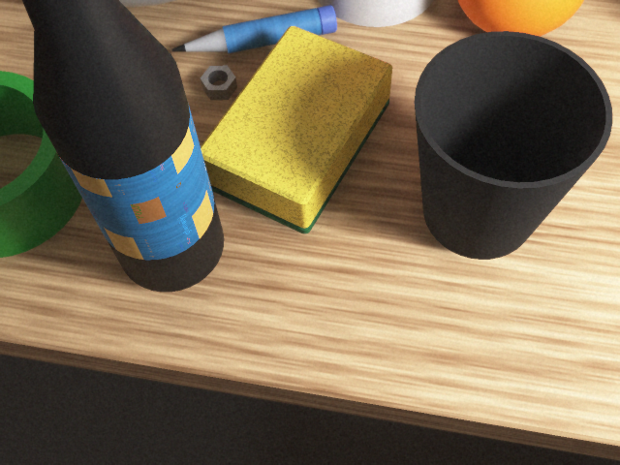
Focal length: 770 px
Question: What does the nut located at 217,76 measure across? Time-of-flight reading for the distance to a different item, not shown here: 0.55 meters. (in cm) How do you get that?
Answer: Distance ~ 47.6 cm
Opposite edges: (201, 83), (236, 83)
Apparent size = 236 - 201 = 35 px
Real size = distance * apparent size / focal length = 47.6 * 35 / 770 = 2.2 cm
